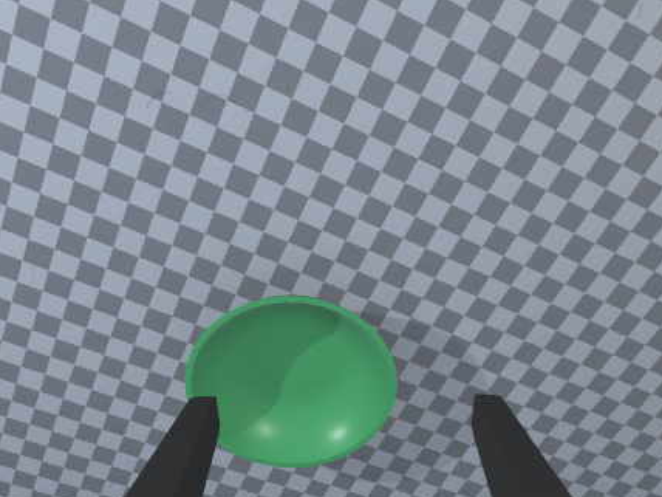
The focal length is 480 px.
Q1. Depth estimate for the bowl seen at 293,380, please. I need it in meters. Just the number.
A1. 0.256

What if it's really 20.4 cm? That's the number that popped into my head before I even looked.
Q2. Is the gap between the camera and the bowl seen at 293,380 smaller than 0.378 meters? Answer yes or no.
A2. yes

